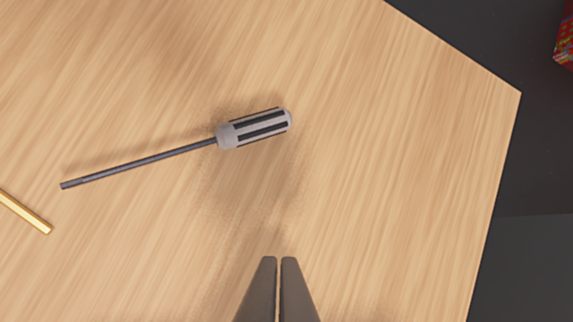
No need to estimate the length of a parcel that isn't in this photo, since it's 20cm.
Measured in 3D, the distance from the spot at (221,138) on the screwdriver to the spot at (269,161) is 3.5cm.
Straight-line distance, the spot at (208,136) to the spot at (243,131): 2.3cm.
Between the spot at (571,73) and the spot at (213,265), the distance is 153.2cm.
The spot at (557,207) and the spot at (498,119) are 112.2cm apart.
